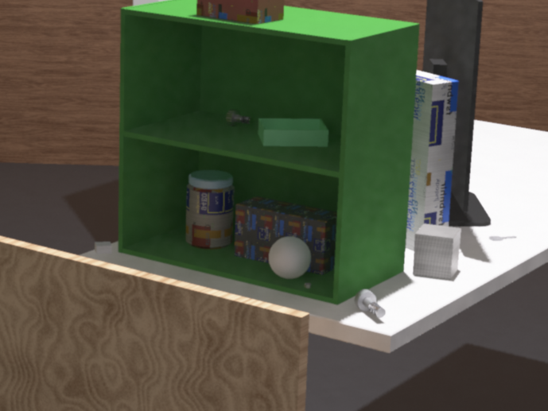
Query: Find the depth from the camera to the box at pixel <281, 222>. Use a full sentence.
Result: The distance from the camera to the box at pixel <281, 222> is 8 ft.
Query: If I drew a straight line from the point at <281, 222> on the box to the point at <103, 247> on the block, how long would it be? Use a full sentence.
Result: Measured in 3D, the distance from the point at <281, 222> on the box to the point at <103, 247> on the block is 1 ft.
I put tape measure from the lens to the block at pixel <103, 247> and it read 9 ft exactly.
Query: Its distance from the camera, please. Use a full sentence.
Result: The distance from the camera to the block at pixel <103, 247> is 9 ft.
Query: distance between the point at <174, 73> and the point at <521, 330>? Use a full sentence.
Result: Taking depth into account, the point at <174, 73> and the point at <521, 330> are 7 ft apart.
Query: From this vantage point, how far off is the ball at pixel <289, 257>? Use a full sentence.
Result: The distance between the lens and the ball at pixel <289, 257> is 8 ft.
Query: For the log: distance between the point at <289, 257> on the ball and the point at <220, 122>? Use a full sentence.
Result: A string stretched from the point at <289, 257> on the ball to the point at <220, 122> would measure 1 ft.
